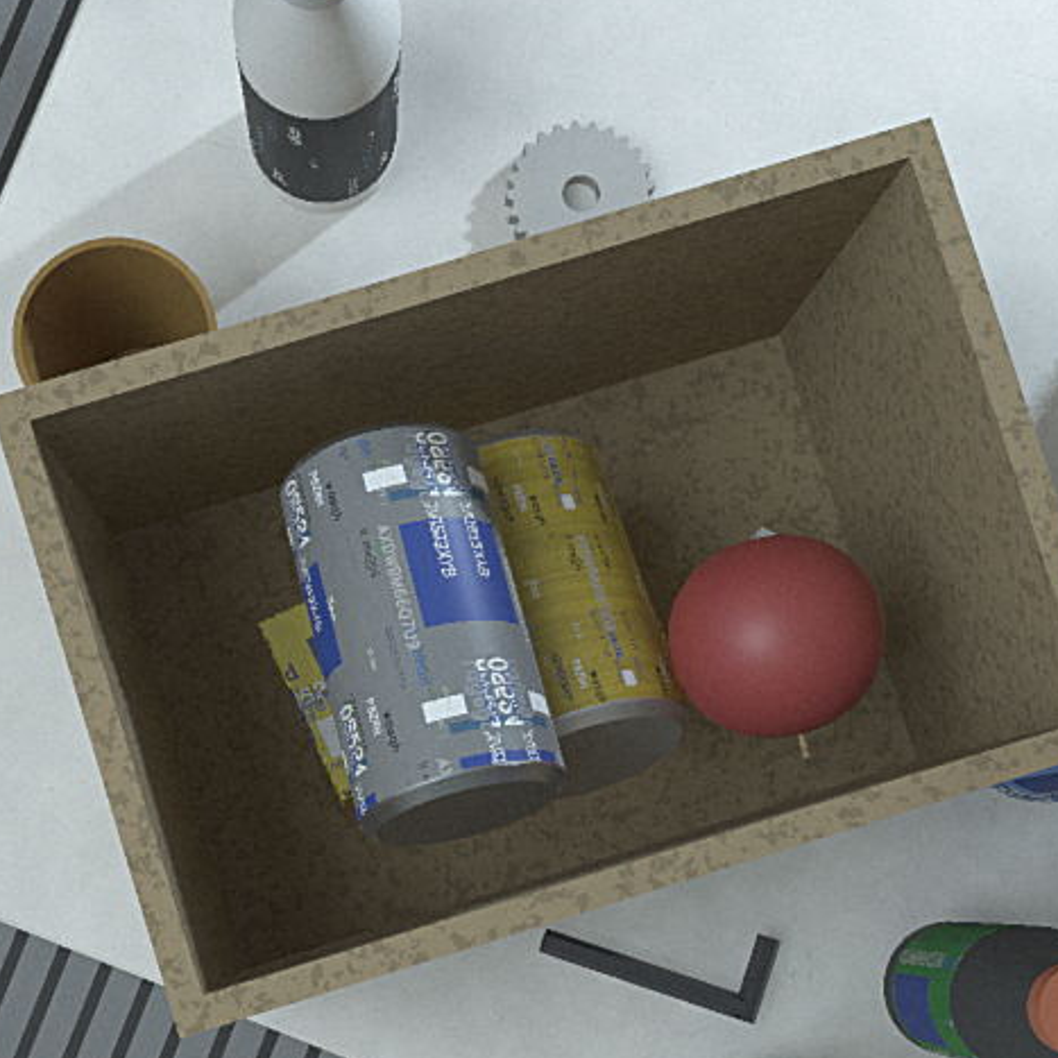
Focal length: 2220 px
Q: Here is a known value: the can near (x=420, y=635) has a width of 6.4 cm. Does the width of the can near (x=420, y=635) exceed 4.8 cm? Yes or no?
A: yes
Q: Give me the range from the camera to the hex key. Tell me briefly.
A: 87.4 cm.
